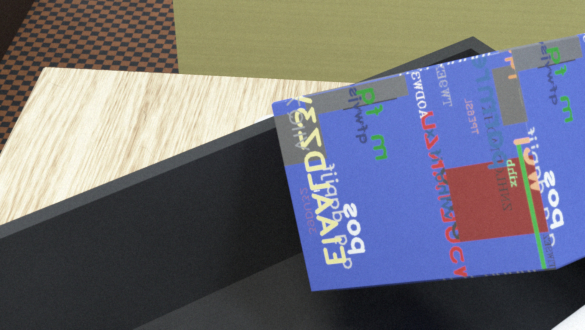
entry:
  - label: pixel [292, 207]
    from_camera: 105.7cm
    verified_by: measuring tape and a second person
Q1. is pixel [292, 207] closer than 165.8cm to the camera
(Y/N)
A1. Y.

